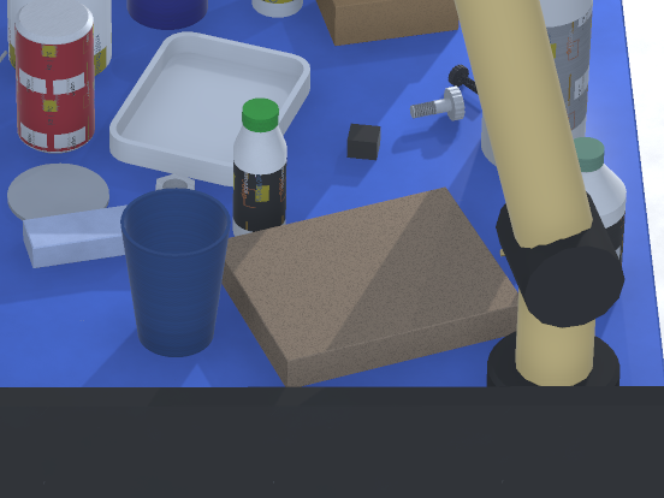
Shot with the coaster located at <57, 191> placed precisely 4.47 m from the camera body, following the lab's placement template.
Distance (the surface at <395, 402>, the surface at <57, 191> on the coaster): 0.92 m
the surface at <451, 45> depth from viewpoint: 4.65 m
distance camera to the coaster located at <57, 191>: 4.47 m
